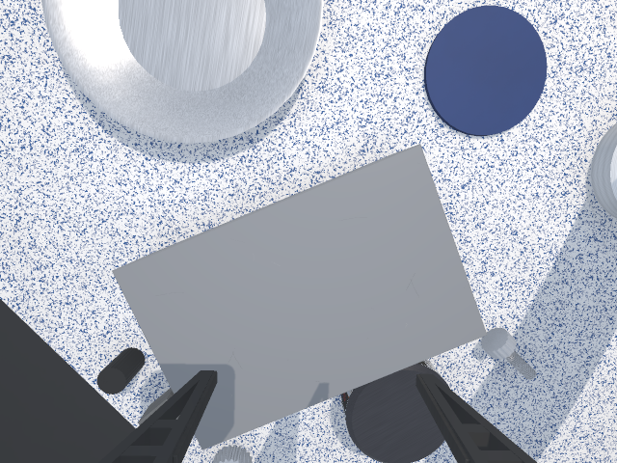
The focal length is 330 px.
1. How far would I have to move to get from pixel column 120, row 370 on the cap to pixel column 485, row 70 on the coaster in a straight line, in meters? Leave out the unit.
0.35
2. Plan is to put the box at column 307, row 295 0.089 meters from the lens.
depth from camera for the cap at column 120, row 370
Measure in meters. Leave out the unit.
0.241
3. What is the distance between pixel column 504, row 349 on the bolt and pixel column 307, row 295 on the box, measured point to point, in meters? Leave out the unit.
0.169
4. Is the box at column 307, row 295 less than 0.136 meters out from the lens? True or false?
False
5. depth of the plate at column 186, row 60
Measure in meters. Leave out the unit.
0.241
